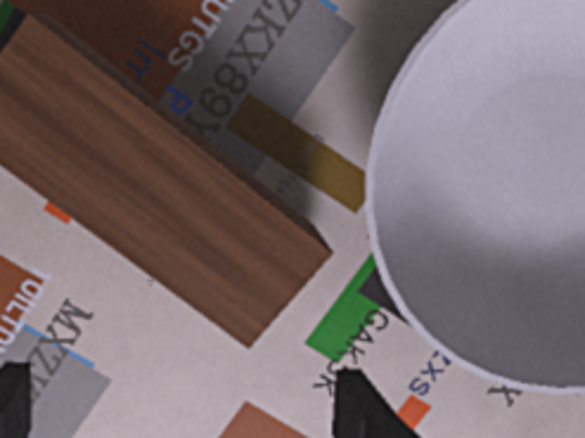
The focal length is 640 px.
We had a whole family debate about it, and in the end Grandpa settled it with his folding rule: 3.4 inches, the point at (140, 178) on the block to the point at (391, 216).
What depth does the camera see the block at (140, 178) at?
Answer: That's 7.7 inches.
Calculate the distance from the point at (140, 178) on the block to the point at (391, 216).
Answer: The answer is 3.4 inches.
